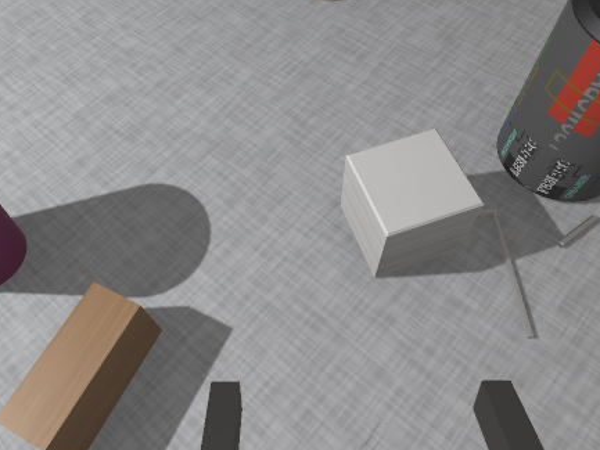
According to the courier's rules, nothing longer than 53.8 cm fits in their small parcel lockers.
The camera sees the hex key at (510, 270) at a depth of 27.7 cm.
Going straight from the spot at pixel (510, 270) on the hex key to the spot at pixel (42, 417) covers 24.9 cm.
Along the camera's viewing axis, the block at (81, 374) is 21.5 cm out.
